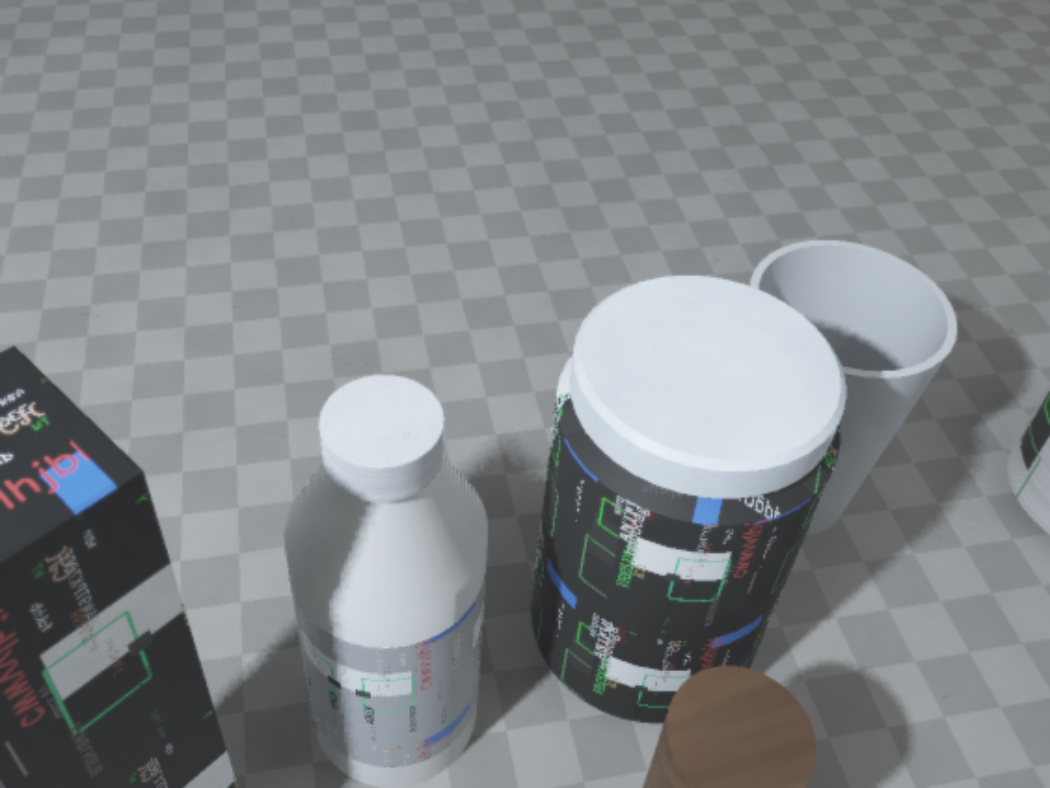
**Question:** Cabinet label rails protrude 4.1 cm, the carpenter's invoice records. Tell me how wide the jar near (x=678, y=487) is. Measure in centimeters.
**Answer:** approximately 7.6 cm

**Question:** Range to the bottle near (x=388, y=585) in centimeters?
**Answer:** approximately 26.7 cm

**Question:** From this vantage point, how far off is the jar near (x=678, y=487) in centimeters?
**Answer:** approximately 27.3 cm

